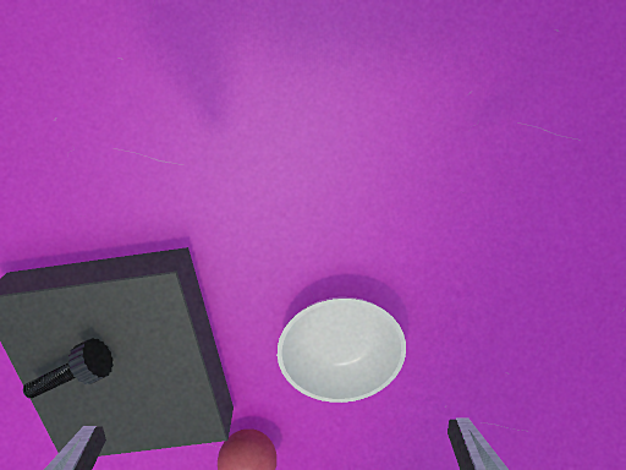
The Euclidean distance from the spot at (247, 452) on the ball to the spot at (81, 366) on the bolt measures 12.9cm.
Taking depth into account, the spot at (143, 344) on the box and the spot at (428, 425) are 21.9cm apart.
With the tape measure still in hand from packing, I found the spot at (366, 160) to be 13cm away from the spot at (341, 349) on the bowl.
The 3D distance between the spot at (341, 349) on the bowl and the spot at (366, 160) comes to 13cm.
